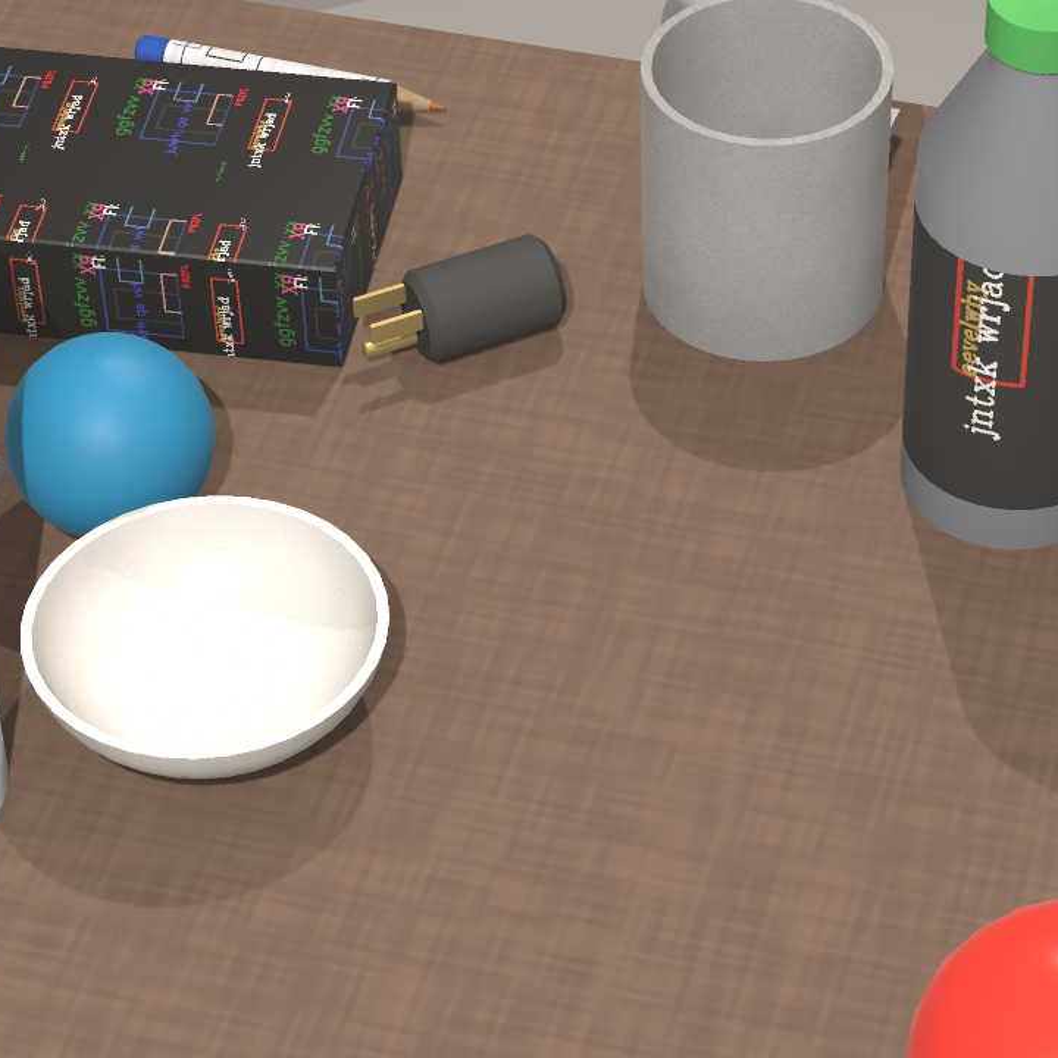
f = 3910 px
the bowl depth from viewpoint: 104 centimetres
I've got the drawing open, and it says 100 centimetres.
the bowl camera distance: 100 centimetres
